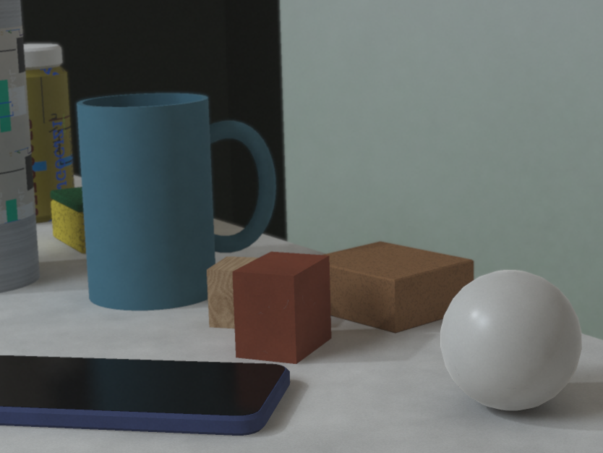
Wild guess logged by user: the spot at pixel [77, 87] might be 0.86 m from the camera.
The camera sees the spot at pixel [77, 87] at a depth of 3.04 m.
